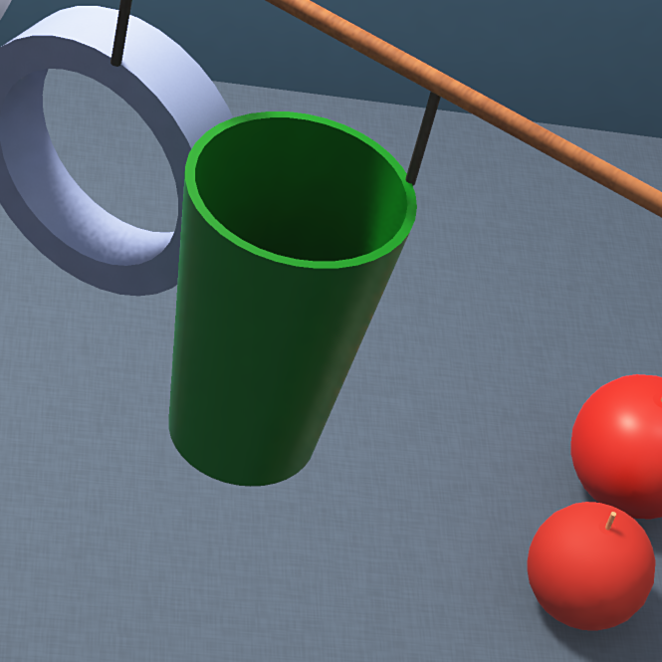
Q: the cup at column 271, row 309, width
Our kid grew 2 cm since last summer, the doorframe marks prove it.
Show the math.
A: Distance ~ 66.3 cm
Endpoints: (177, 293), (376, 306)
Size in pixels = sqrt((376 - 177)**2 + (306 - 293)**2) = 199 px
Focal length ~ 2160 px
Real size = distance * size in pixels / focal length = 66.3 * 199 / 2160 = 6.1 cm
